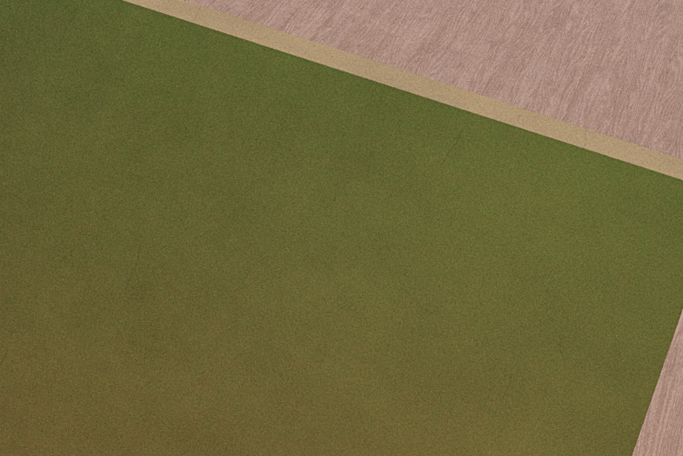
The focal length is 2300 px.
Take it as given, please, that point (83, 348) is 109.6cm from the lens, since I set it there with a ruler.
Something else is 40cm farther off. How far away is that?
149.6cm
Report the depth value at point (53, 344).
109.9cm
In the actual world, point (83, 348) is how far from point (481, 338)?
19.4cm
